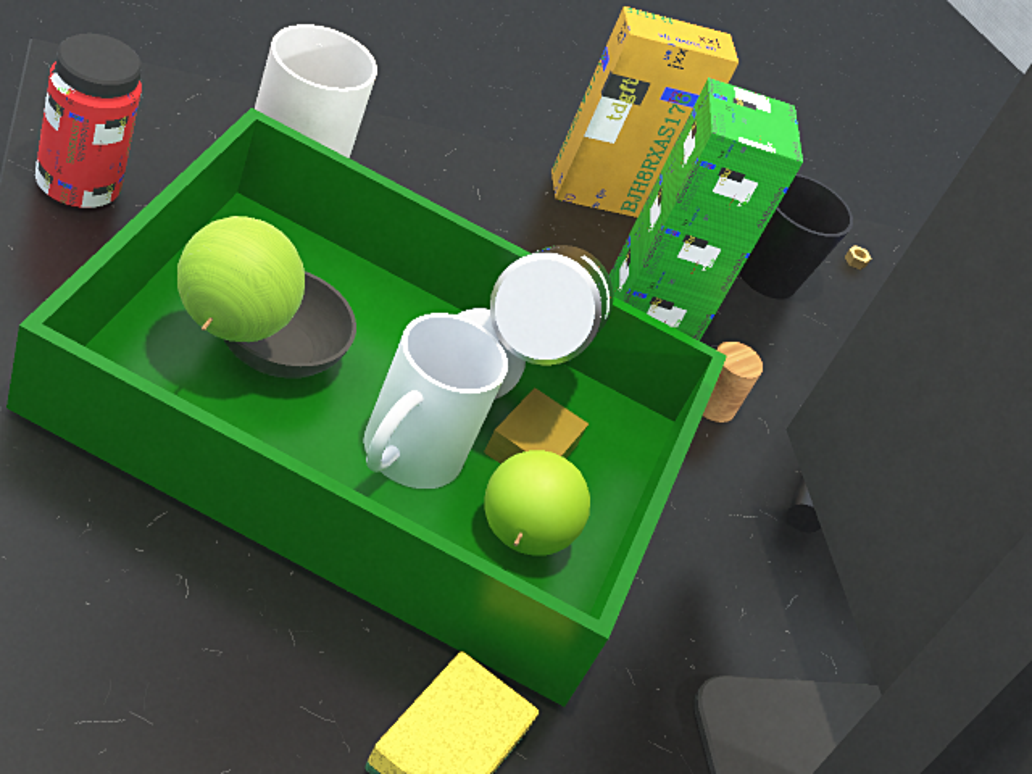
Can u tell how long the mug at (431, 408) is 11.8 centimetres
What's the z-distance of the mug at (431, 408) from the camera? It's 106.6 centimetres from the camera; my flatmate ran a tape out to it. 106.6 centimetres
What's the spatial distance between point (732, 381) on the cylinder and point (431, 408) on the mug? 30.5 centimetres
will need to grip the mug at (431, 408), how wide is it 7.4 centimetres
